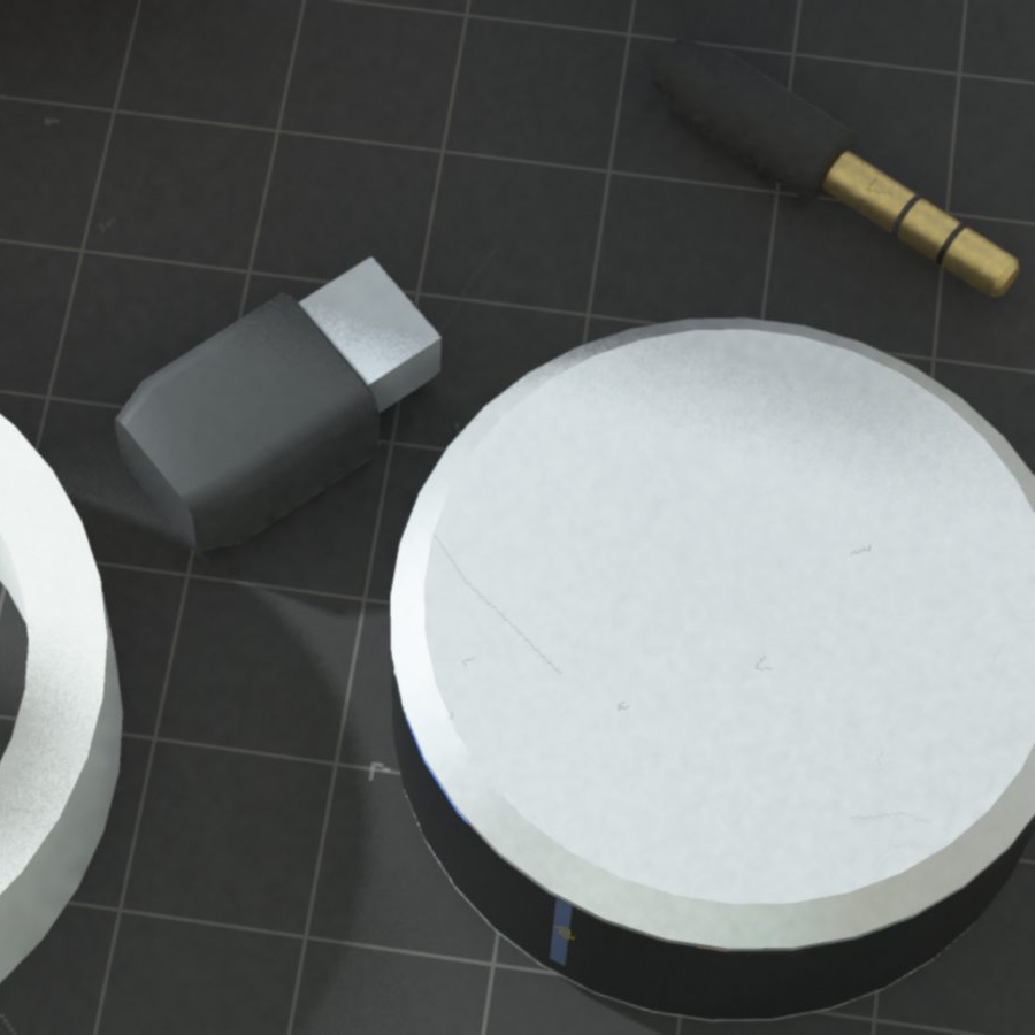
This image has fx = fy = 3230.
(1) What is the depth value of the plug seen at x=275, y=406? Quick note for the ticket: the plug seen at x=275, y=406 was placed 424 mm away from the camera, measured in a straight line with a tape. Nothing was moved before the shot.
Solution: The stated value is 424 mm.
